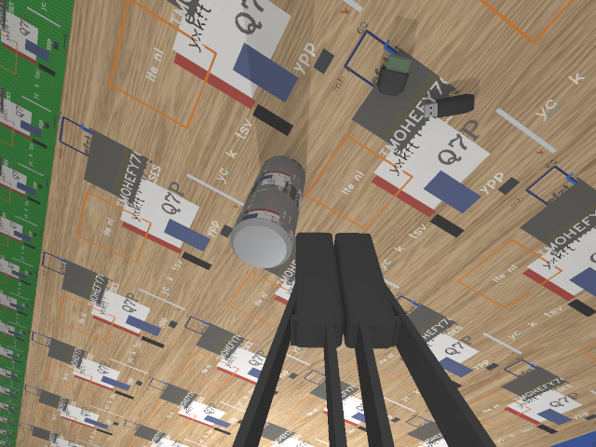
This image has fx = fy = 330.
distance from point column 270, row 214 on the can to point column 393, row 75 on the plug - 16.7 cm.
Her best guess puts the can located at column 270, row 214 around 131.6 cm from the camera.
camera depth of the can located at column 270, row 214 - 27 cm.
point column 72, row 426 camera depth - 86.8 cm.
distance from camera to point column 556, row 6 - 27.1 cm.
